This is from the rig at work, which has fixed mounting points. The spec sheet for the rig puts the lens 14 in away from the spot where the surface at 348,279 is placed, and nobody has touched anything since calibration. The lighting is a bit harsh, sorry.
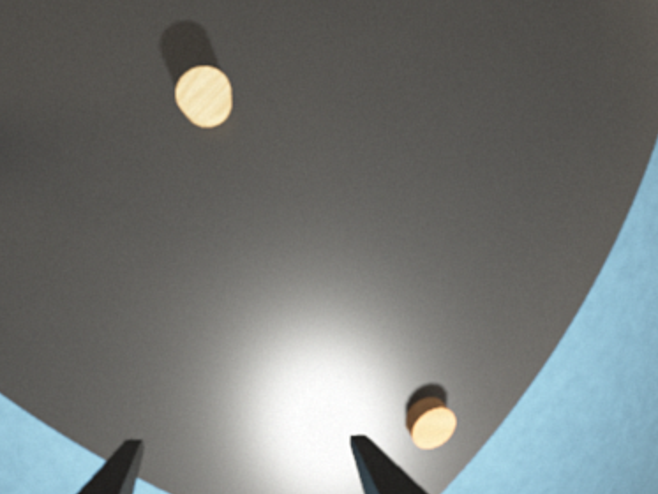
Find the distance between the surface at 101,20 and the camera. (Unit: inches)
10.9 in
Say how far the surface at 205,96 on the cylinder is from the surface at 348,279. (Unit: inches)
7.3 in
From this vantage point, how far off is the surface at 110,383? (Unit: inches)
12.8 in
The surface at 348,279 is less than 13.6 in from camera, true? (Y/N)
N
